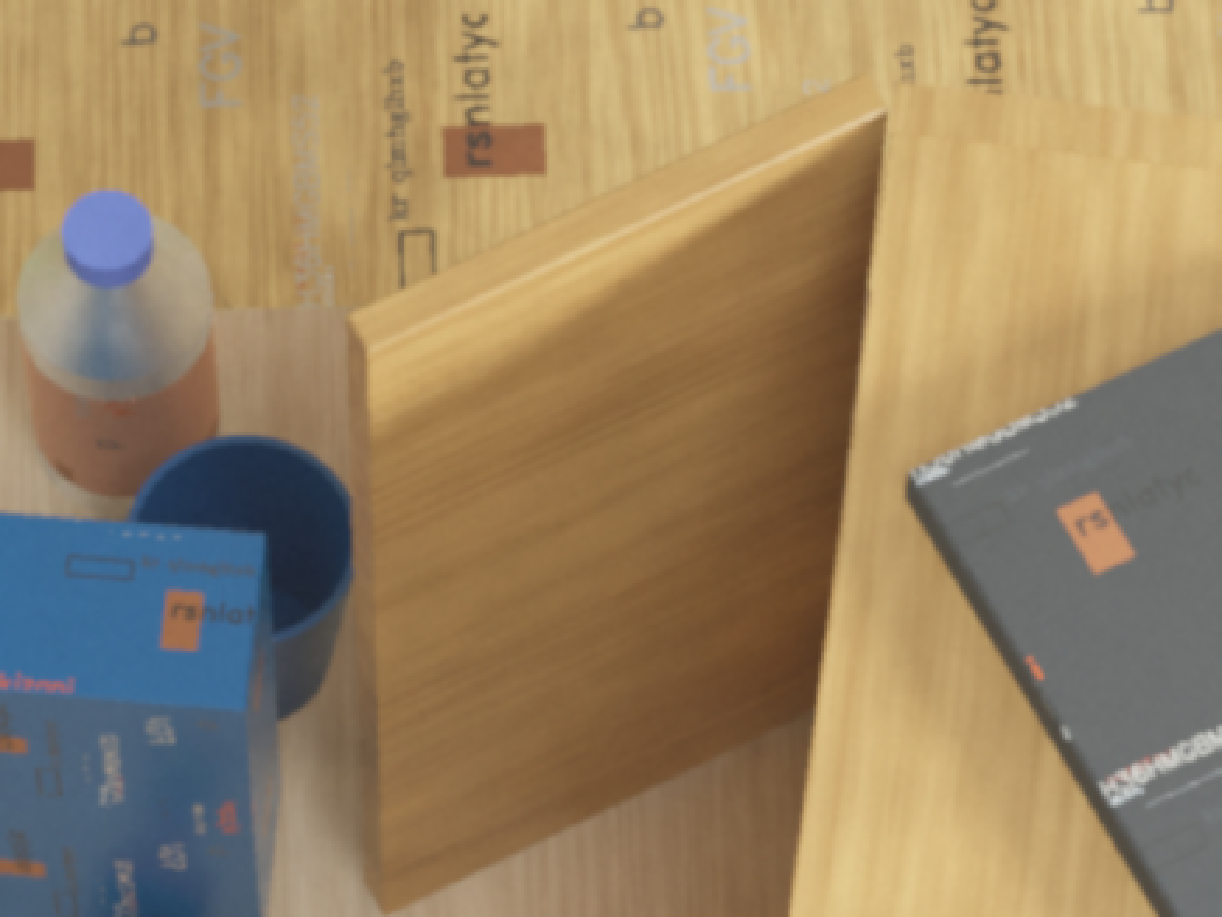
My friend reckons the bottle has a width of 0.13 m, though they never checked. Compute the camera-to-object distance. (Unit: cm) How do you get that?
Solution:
Actual span ≈ 6.3 cm
Opposite edges: (26, 362), (213, 342)
Apparent span = √((213 − 26)² + (362 − 342)²) = 188 px
Focal length ≈ 6630 px
Distance = focal length × actual span ÷ apparent span = 6630 × 6.3 ÷ 188 = 222.2 cm
